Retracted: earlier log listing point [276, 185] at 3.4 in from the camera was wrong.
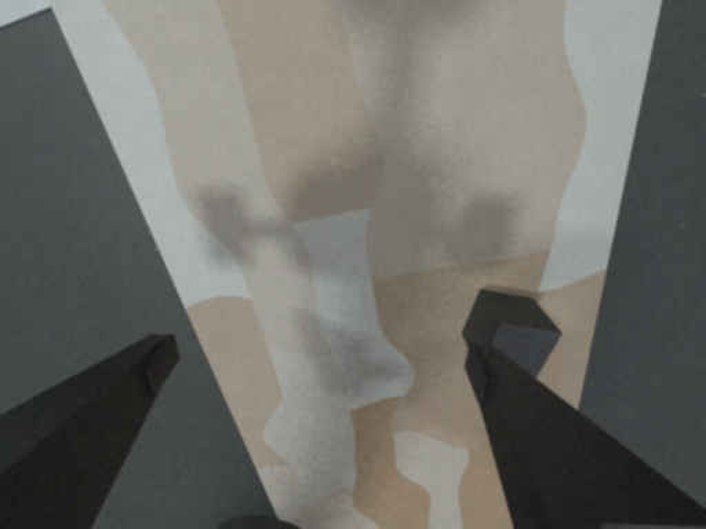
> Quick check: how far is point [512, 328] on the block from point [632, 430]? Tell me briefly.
6.4 in or so.
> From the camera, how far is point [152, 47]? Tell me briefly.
5.3 in.
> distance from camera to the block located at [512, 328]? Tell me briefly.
Approximately 6.2 in.
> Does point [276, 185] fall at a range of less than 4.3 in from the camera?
No
